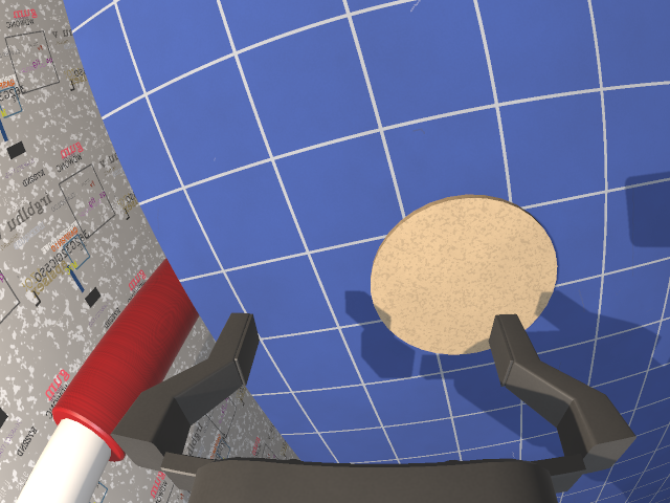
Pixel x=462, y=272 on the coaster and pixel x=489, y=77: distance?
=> 3.6 inches
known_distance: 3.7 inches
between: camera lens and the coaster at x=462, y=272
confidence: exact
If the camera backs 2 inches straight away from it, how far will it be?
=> 5.7 inches
